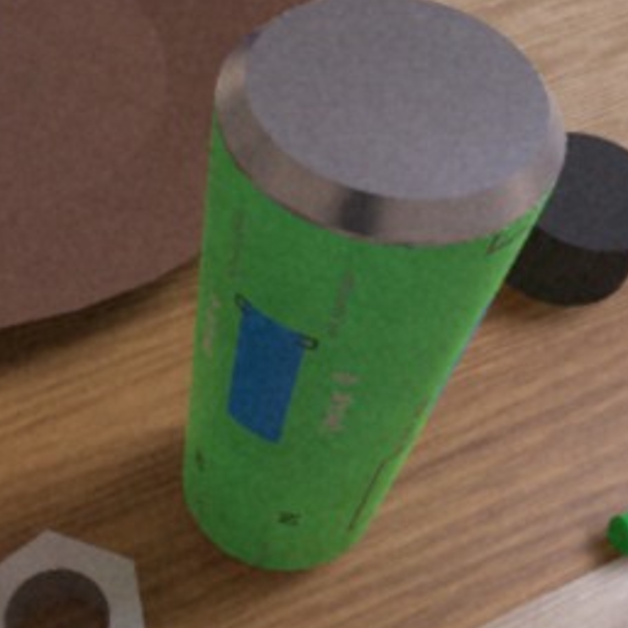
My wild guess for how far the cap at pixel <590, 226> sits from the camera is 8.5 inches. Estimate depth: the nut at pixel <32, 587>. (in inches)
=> 7.9 inches
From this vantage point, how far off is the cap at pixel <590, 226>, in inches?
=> 11.1 inches
